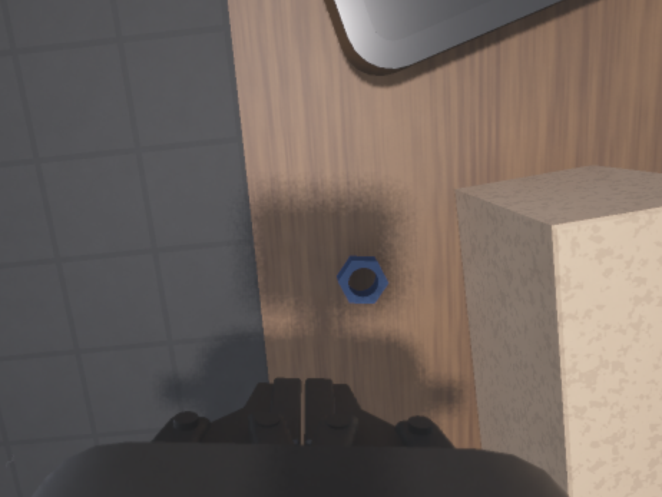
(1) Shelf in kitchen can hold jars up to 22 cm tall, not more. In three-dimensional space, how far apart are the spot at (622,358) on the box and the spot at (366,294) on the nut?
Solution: 9.3 cm
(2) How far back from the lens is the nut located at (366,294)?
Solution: 21.5 cm
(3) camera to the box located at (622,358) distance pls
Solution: 14.1 cm
